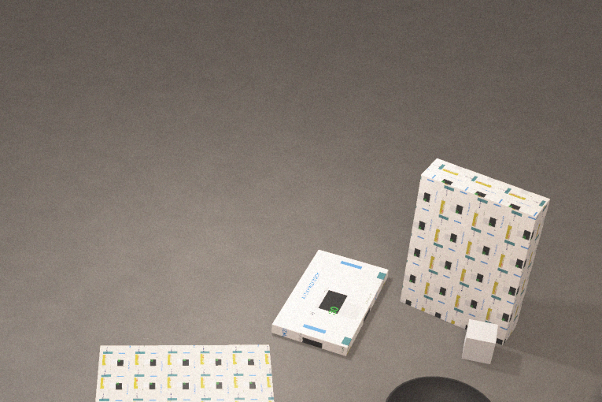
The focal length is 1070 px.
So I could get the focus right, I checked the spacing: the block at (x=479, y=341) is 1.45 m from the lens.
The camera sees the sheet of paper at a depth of 1.42 m.
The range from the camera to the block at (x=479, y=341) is 1.45 m.
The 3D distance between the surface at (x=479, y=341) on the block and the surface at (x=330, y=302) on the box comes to 0.22 m.
